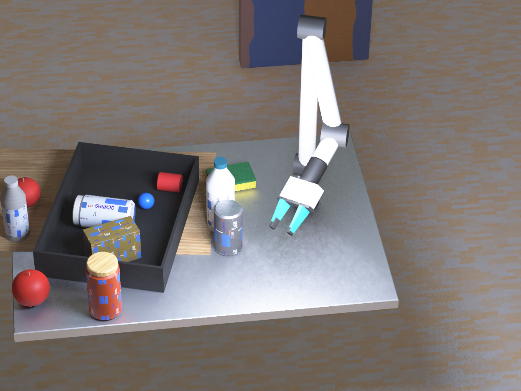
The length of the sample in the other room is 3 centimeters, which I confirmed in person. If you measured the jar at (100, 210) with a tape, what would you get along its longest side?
14 centimeters.

